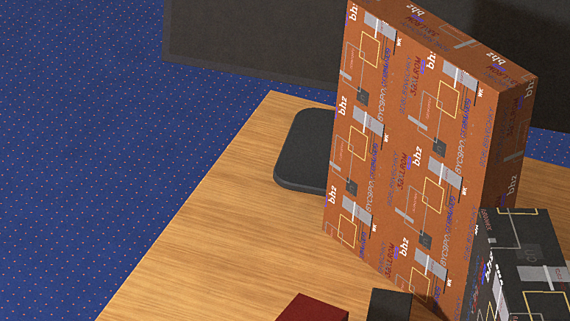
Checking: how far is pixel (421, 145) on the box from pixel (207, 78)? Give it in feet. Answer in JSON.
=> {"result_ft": 5.5}
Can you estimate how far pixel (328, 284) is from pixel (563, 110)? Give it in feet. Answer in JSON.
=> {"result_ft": 1.1}
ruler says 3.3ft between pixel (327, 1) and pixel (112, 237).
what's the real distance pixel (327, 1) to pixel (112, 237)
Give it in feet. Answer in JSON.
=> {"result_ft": 3.3}
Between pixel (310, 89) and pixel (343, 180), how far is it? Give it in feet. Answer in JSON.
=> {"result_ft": 4.6}
